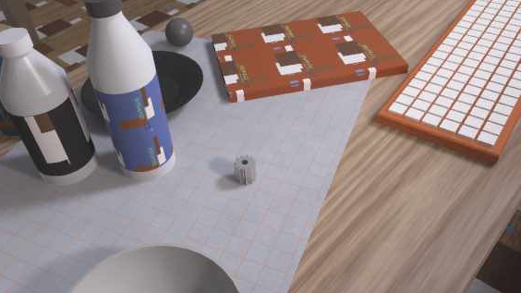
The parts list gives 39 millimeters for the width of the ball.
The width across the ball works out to 39 millimeters.
